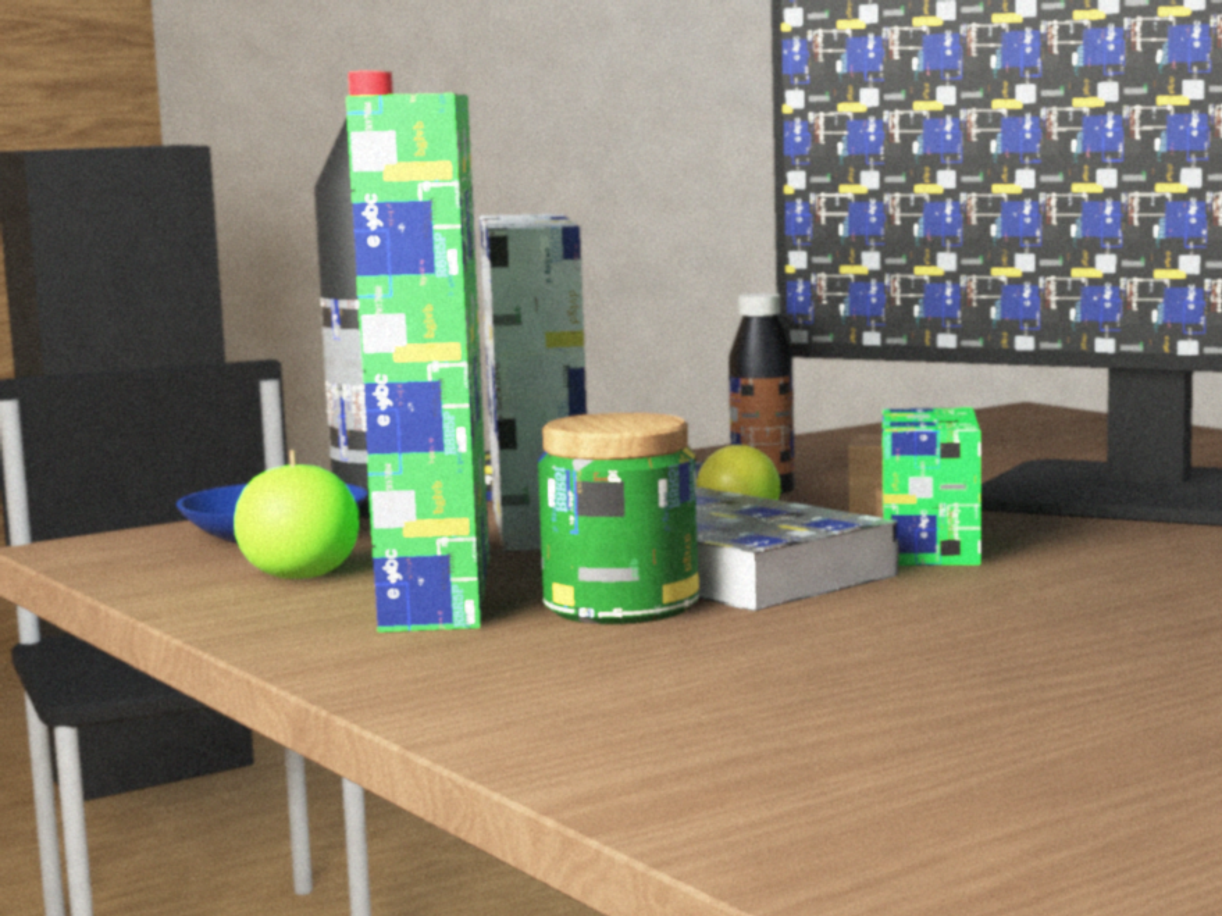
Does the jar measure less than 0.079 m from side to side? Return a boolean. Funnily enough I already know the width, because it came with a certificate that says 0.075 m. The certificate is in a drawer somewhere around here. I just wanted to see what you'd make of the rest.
True
